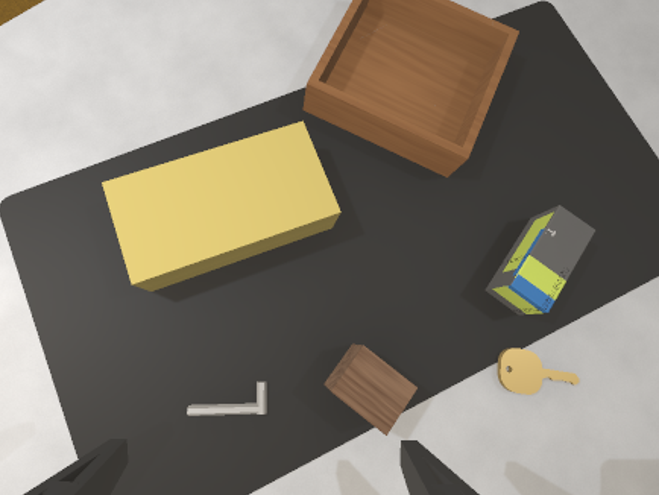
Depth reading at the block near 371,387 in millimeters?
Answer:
~203 millimetres
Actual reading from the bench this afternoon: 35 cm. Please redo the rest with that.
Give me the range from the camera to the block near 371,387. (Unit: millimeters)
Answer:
350 millimetres
